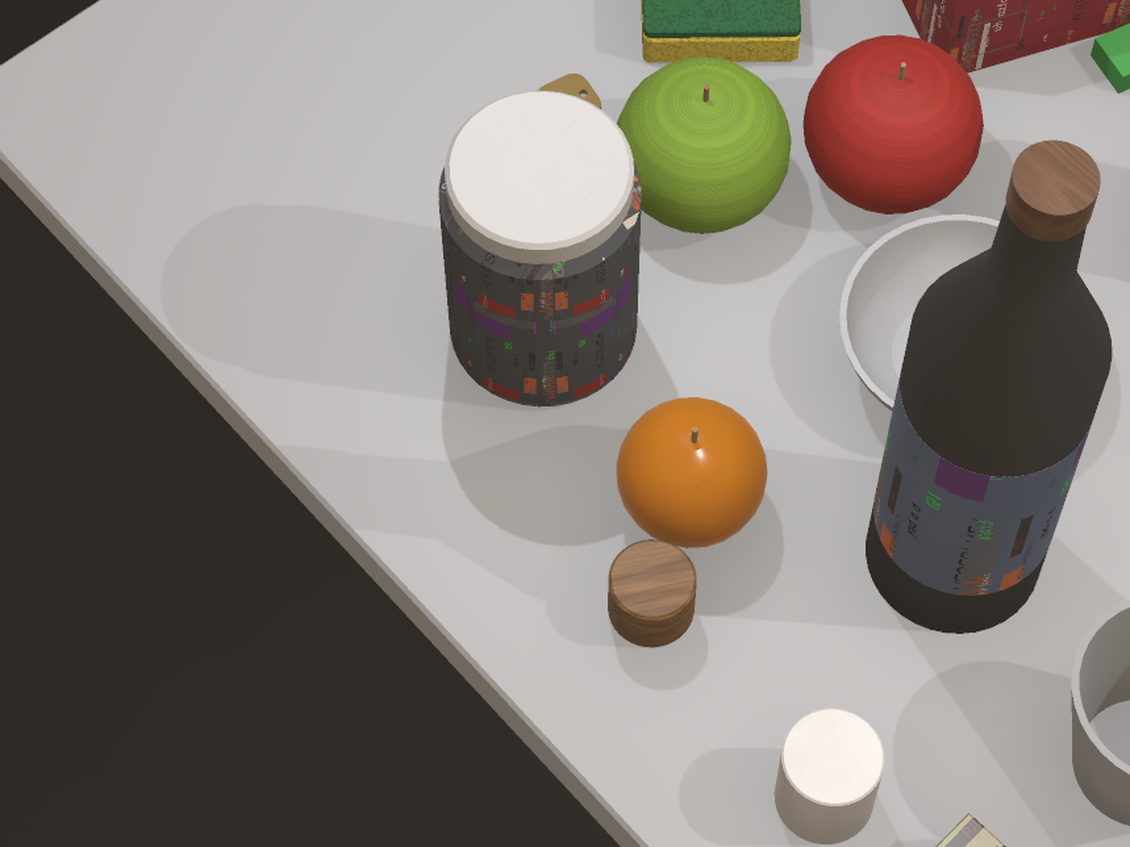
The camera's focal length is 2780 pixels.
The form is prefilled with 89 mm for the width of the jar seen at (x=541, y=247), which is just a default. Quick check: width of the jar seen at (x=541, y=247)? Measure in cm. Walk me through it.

Distance from the camera ≈ 114.8 cm
Edge pixels: (443, 248), (638, 248)
Size in pixels = 638 − 443 = 195 px
Real size = distance from the camera × size in pixels ÷ focal length = 114.8 × 195 ÷ 2780 = 8.1 cm
